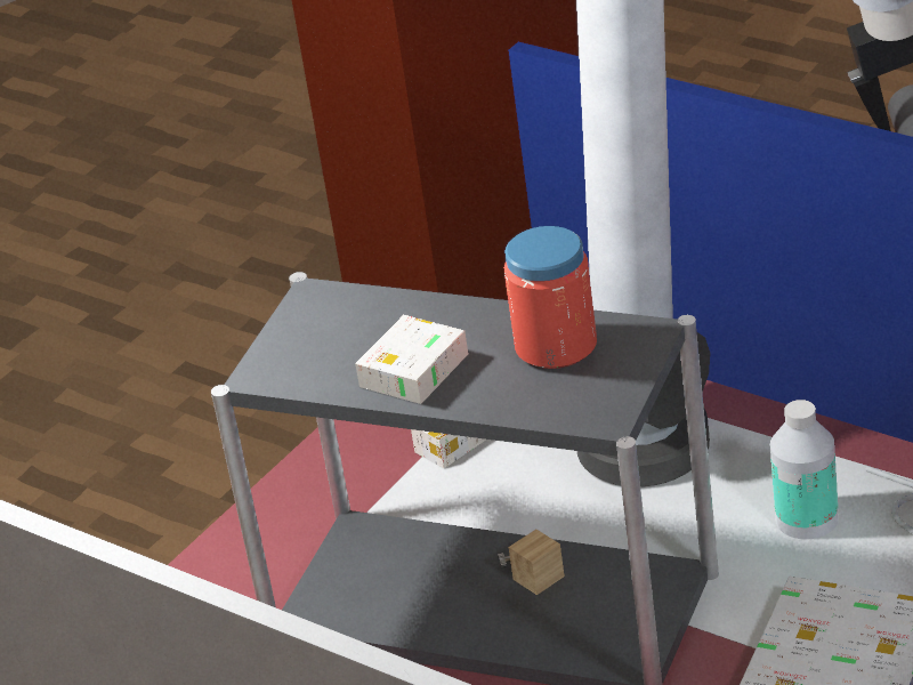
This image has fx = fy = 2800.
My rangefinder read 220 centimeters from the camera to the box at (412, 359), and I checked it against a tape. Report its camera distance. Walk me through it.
Distance ≈ 220.0 cm, as given
Answer: 220.0 cm
